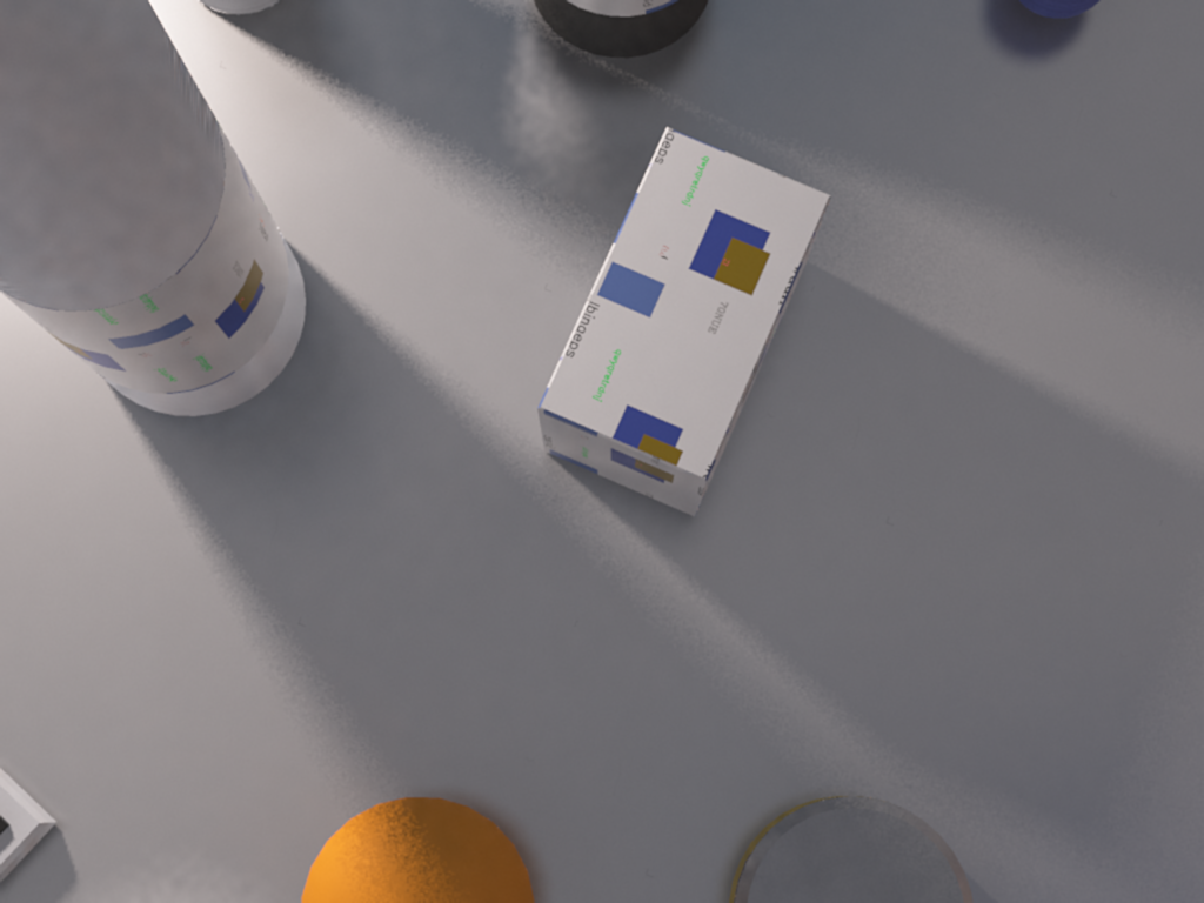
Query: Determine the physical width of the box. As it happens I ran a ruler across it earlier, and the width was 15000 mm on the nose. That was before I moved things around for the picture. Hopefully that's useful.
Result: About 64 mm, going by the photo. Is 15000 mm a typo?
